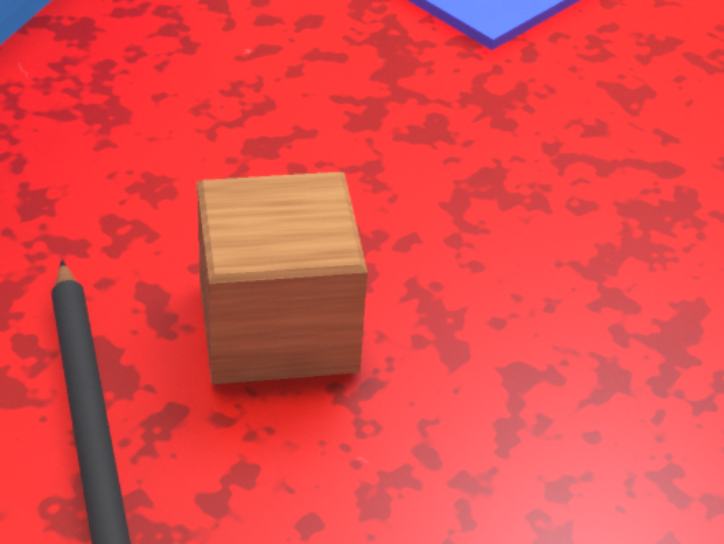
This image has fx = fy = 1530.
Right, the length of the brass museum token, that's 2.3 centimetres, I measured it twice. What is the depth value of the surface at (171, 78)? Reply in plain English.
The distance between the lens and the surface at (171, 78) is 45.2 centimetres.
